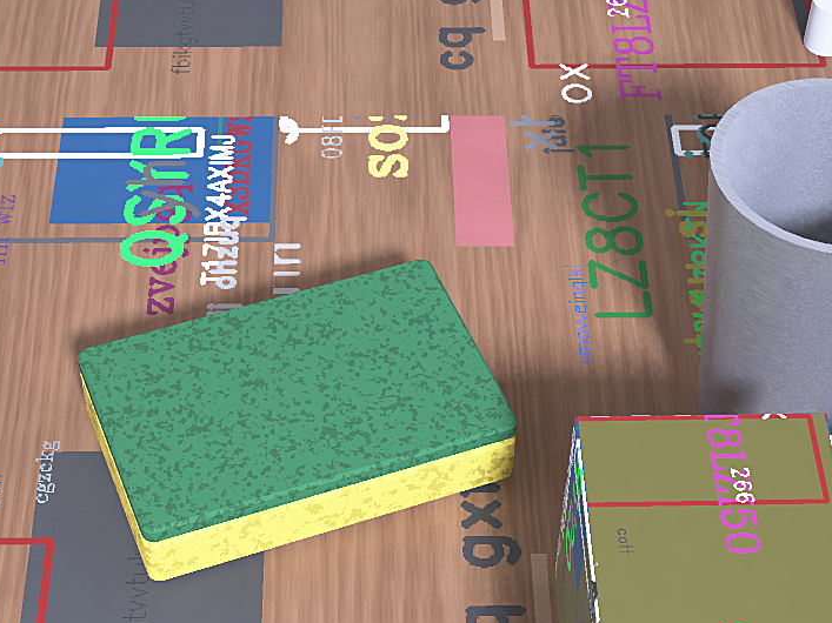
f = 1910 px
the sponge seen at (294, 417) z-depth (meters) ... 0.534
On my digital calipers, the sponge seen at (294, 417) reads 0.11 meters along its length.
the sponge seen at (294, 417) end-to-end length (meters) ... 0.11
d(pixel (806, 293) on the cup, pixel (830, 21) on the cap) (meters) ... 0.209
